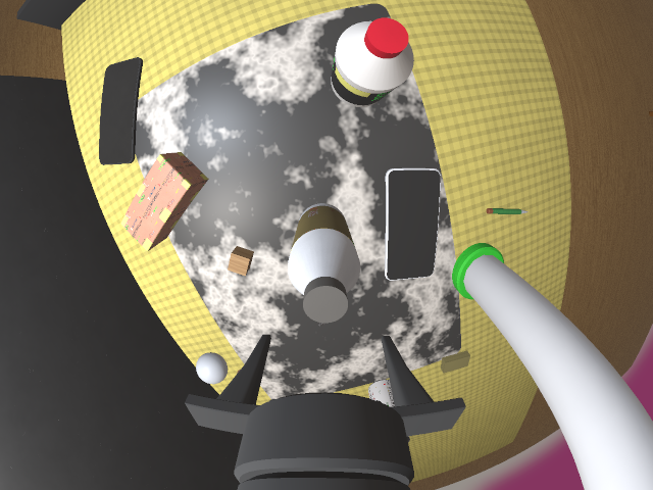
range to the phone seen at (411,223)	32.8 centimetres
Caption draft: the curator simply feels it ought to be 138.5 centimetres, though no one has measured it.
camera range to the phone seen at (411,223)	32.8 centimetres
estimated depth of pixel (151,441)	37.4 centimetres
